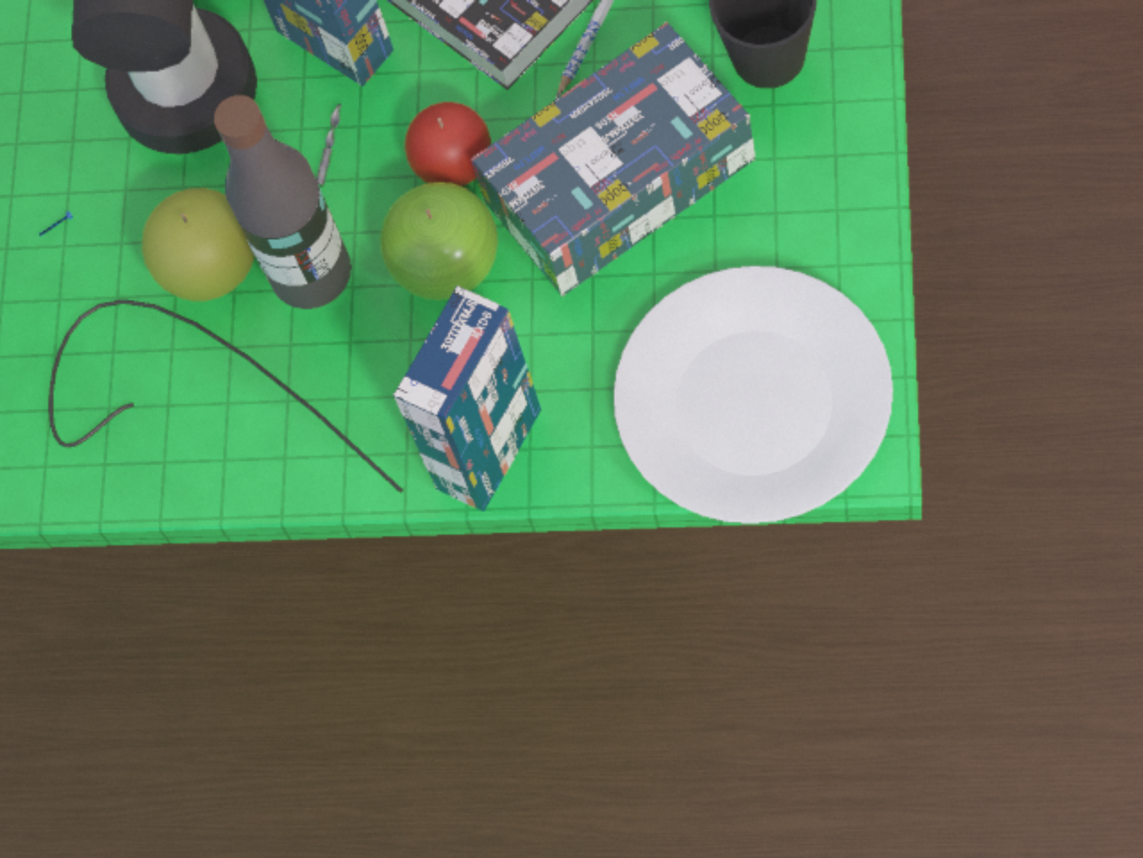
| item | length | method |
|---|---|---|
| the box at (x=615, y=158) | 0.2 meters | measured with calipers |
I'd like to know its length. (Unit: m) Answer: 0.2 meters
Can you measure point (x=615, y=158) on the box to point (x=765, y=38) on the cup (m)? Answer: about 0.2 meters
